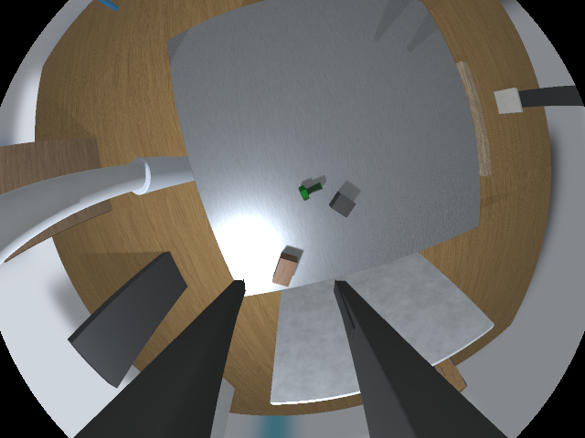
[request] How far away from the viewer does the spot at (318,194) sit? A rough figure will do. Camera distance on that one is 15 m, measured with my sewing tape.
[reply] That 15 m doesn't fit this picture. I'd estimate 15 inches.
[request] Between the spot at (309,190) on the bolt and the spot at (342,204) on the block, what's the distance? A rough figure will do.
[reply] Around 3 inches.
